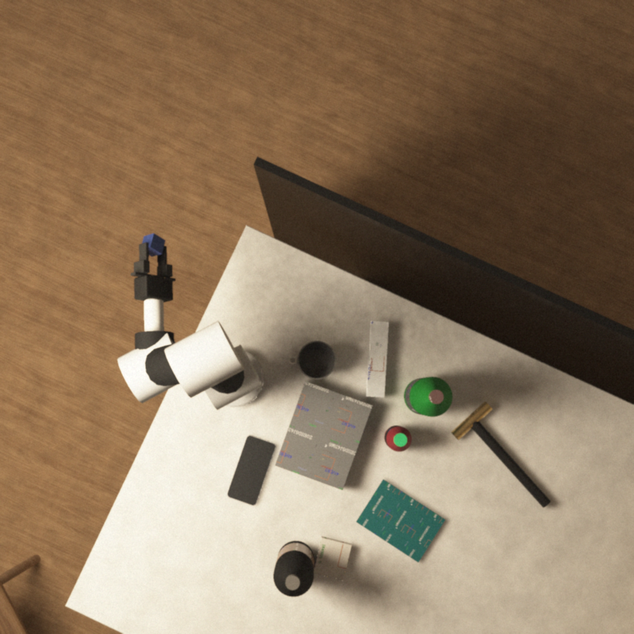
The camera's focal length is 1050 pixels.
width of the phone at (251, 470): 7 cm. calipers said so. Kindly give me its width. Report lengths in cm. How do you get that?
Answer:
Physical size: about 7.0 cm (your figure)
There's nothing to calculate: the width is 7.0 cm.
